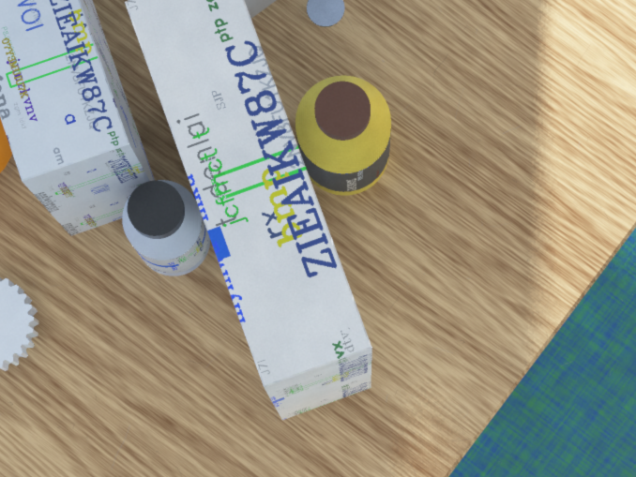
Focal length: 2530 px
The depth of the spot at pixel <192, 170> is 47.6 in.
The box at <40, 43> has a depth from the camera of 50.4 in.
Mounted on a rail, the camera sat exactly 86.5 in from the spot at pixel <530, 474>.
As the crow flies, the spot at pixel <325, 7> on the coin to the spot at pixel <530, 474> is 29.2 in.
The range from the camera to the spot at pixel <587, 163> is 61.2 in.
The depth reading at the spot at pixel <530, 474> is 86.5 in.
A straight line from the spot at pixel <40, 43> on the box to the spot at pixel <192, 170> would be 5.2 in long.
